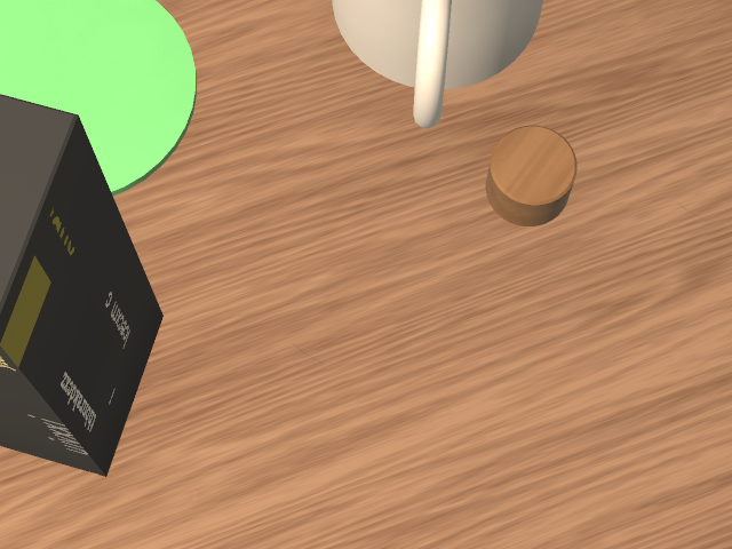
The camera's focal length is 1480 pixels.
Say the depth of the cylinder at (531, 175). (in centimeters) 53.3
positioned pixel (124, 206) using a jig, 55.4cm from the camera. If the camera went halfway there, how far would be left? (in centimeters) 27.7
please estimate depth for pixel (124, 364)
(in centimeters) 50
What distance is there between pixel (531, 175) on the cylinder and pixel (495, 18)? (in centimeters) 5.7
